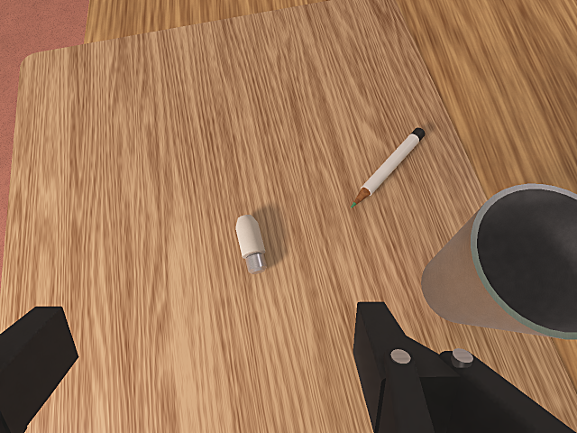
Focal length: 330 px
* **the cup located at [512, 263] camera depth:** 22 centimetres.
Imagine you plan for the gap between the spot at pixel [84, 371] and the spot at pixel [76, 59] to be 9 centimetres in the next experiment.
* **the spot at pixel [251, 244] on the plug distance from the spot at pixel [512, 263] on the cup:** 18 centimetres.
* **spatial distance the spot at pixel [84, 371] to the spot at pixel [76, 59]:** 30 centimetres.
